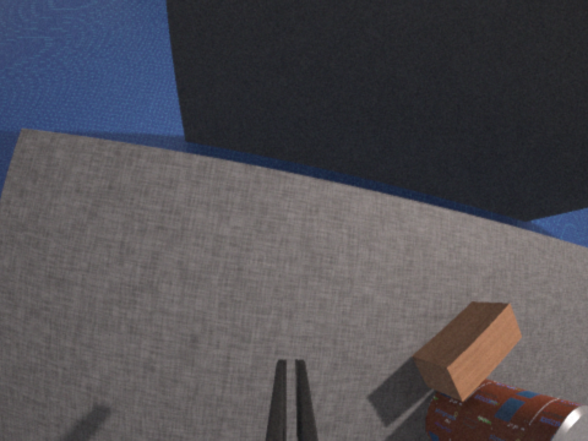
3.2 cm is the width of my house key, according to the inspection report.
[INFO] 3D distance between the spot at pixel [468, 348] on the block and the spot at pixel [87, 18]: 161 cm
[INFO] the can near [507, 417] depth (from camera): 15.1 cm
